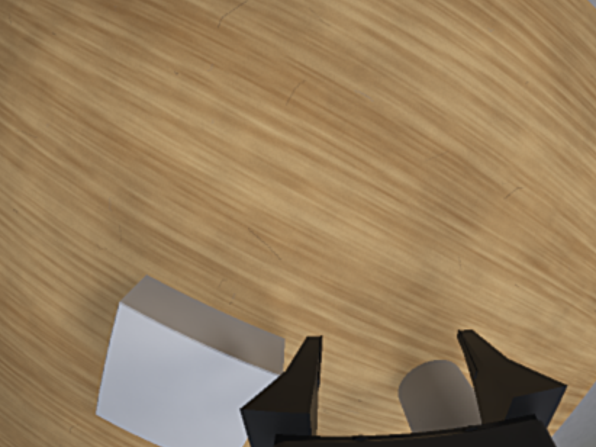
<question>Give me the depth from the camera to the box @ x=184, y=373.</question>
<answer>18 centimetres from the camera.</answer>
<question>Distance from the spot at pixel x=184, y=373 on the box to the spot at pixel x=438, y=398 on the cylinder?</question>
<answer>I'd say 14.2 centimetres.</answer>
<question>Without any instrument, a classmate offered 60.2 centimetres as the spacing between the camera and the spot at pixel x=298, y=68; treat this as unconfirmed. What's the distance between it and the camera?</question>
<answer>18 centimetres, roughly.</answer>
